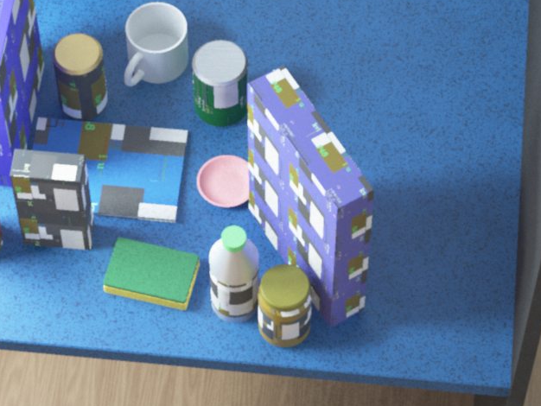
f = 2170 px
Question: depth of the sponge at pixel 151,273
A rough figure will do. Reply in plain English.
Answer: Looks like 2.8 m.

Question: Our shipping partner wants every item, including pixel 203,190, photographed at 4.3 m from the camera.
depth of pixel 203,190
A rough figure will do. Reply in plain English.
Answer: Around 2.9 m.

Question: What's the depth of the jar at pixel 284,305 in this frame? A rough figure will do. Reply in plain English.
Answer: It's roughly 2.7 m from the lens.

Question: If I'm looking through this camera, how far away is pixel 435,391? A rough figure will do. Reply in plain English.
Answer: Somewhere near 3.6 m.

